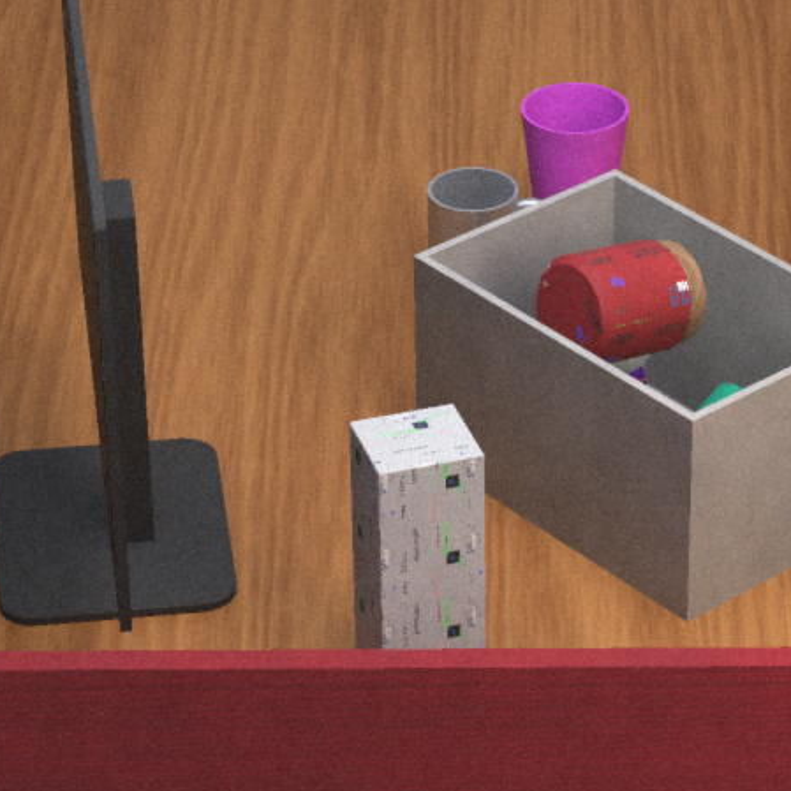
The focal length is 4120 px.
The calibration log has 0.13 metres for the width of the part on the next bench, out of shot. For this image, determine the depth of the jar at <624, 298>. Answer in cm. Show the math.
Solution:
Real size ≈ 8.3 cm
Edge pixels: (609, 245), (632, 358)
Apparent size = √((632 − 609)² + (358 − 245)²) = 115 px
Depth = focal length × real size / apparent size = 4120 × 8.3 / 115 = 297.4 cm
